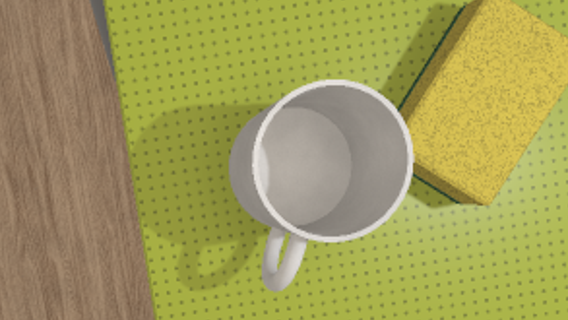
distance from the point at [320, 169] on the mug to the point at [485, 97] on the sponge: 106mm.
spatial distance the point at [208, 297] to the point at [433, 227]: 163mm.
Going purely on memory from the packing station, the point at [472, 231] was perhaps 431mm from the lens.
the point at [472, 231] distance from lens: 405mm.
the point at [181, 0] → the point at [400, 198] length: 190mm.
